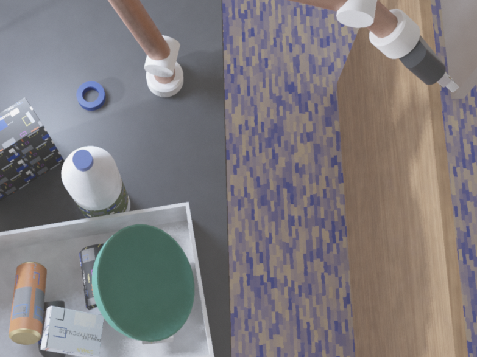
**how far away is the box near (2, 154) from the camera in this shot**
4.5 ft

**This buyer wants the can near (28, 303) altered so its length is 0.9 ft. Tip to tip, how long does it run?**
0.5 ft

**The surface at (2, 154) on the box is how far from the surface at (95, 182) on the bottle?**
0.6 ft

